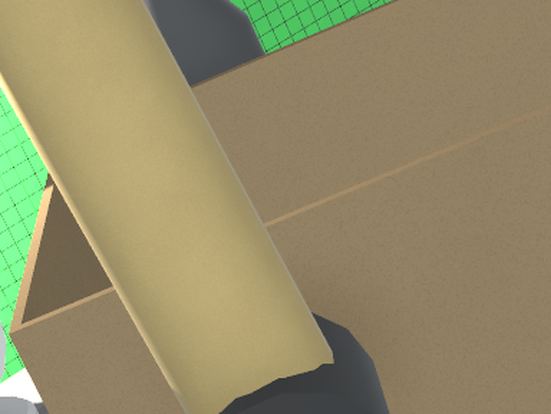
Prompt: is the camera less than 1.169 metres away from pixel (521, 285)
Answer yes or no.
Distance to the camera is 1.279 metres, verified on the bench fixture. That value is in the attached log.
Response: no

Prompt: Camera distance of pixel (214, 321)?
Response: approx. 1.142 metres

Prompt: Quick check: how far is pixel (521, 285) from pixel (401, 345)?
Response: approx. 0.076 metres

